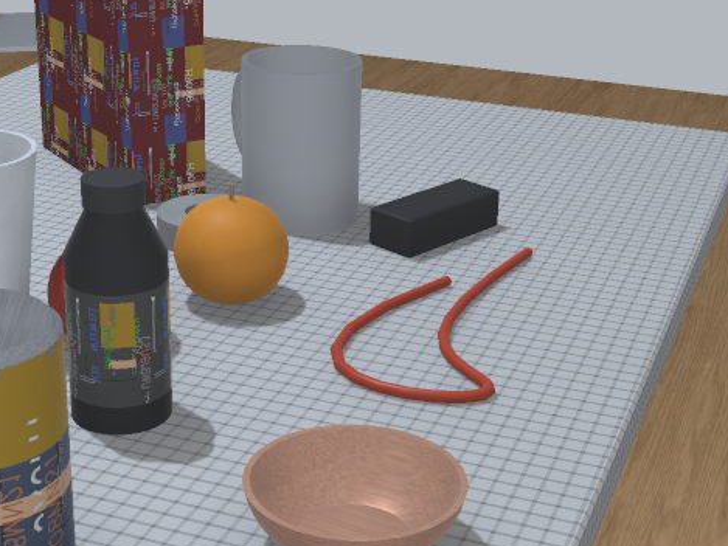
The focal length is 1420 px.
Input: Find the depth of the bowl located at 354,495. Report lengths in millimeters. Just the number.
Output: 633
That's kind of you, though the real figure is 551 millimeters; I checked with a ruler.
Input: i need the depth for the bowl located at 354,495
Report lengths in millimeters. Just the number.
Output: 551
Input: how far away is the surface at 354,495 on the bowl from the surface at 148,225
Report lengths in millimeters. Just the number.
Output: 139
